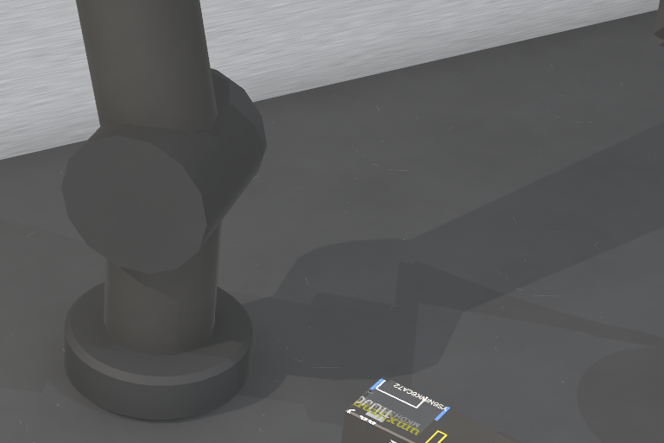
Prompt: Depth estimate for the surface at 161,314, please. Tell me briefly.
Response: The depth of the surface at 161,314 is 1089 mm.

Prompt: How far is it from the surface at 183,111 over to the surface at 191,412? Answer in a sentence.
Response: The segment joining the surface at 183,111 and the surface at 191,412 has a length of 201 mm.

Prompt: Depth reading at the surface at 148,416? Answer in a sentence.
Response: Along the camera's viewing axis, the surface at 148,416 is 1100 mm out.

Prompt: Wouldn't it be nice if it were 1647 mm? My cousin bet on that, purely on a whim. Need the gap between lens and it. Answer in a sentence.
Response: The range from the camera to the surface at 148,416 is 1100 mm.

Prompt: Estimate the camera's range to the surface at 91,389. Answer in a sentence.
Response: In camera coordinates, the surface at 91,389 has a depth of 1105 mm.

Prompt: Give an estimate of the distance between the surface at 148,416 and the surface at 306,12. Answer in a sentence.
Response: Measured point to point, the surface at 148,416 and the surface at 306,12 are 464 mm apart.

